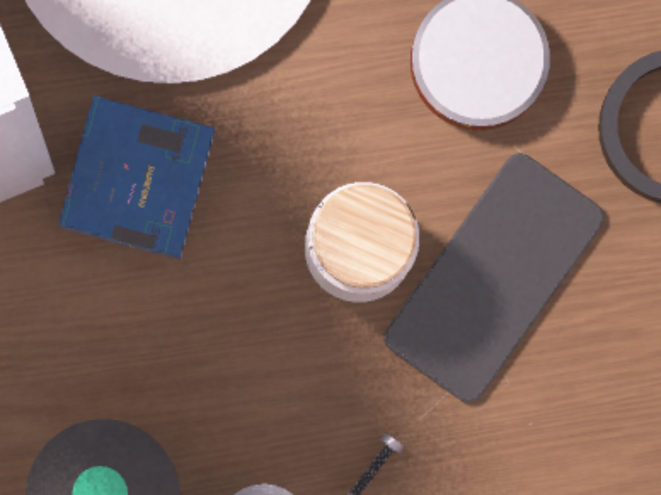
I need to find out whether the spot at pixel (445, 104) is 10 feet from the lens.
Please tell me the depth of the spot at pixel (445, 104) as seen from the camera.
9.1 feet
